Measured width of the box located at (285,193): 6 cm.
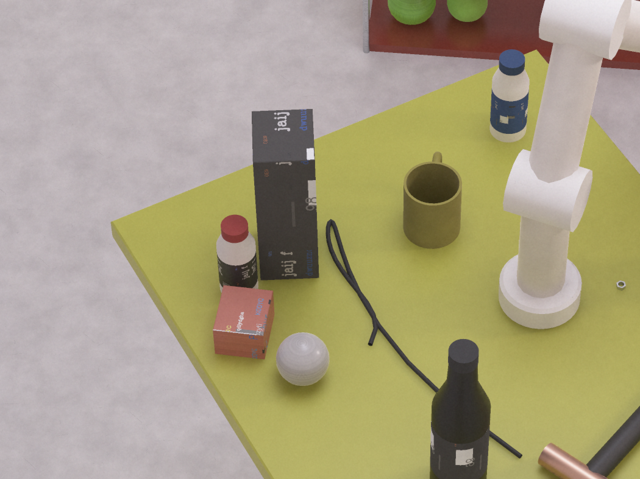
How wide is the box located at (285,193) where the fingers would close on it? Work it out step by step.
Real size ≈ 6.0 cm, as given
No estimate is needed, so the answer is 6.0 cm.
